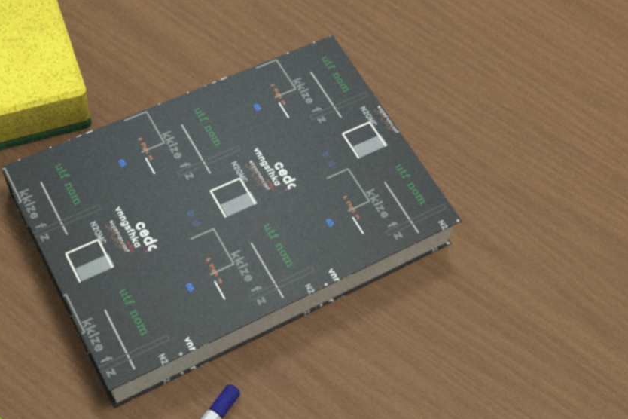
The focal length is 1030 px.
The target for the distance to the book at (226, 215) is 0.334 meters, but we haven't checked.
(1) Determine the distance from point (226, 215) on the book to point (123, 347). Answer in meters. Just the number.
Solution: 0.077
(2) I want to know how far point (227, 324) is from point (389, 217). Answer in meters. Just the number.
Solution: 0.091
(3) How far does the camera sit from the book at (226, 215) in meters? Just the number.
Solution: 0.467
